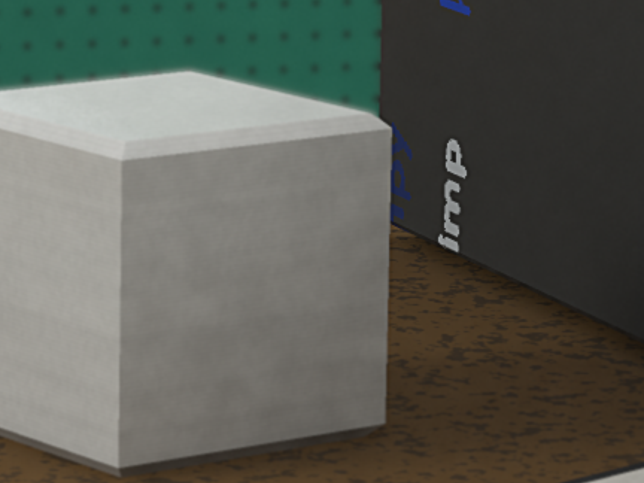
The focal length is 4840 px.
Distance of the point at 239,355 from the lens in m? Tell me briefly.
Somewhere near 0.407 metres.
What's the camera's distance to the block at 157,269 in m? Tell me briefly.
Approximately 0.4 metres.
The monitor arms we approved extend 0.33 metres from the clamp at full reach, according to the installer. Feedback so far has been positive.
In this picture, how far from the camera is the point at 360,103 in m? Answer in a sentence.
I'd estimate 3.495 metres.
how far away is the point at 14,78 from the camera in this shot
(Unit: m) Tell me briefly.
3.401 metres, roughly.
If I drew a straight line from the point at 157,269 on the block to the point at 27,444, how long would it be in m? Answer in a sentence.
They're about 0.023 metres apart.
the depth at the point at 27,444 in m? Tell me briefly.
Looks like 0.413 metres.
